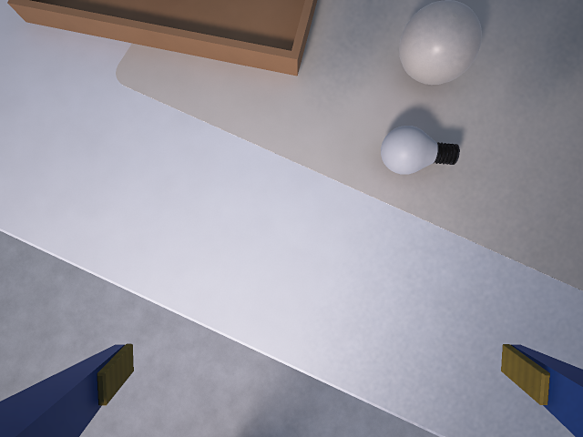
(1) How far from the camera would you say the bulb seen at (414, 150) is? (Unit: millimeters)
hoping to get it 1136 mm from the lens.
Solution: ~271 mm
